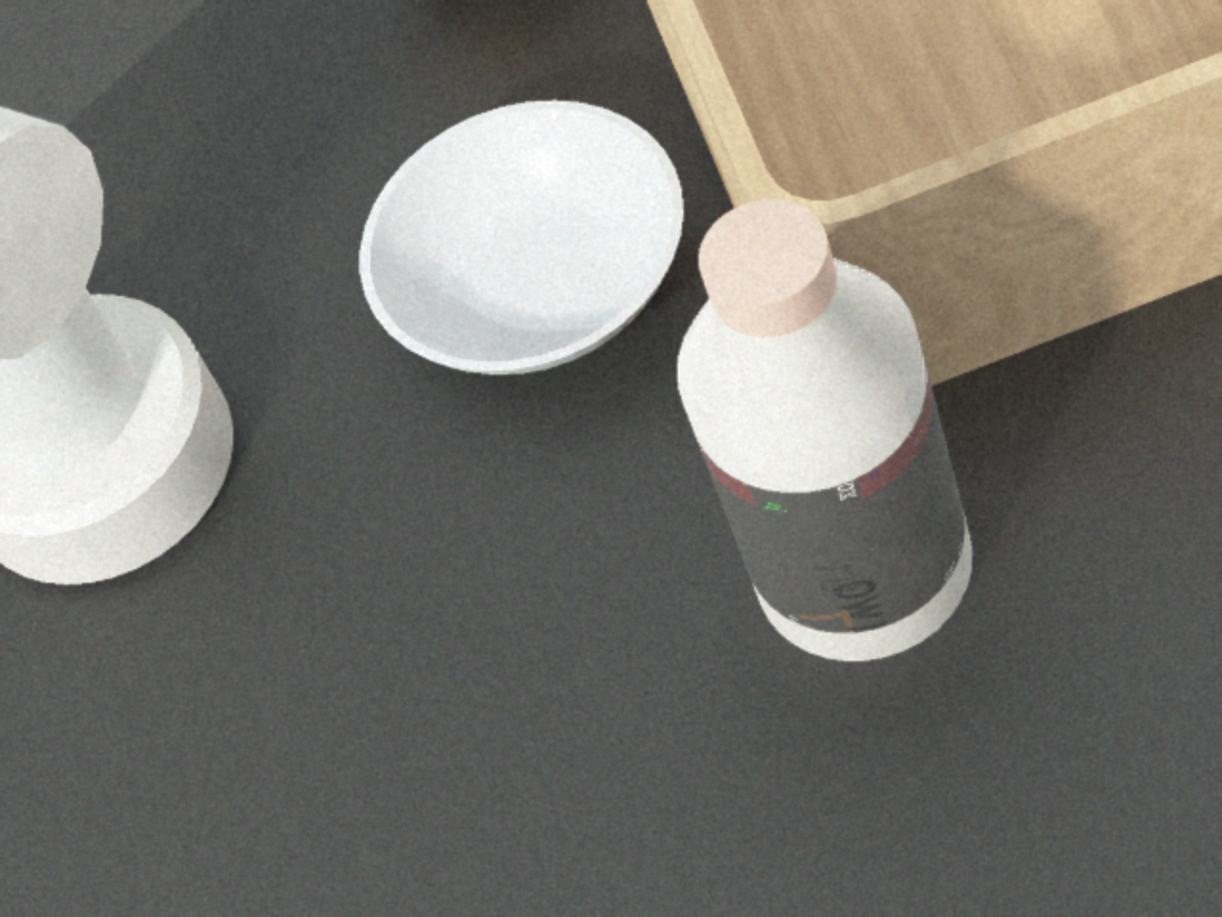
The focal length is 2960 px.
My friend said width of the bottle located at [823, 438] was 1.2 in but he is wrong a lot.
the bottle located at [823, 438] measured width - 2.2 in
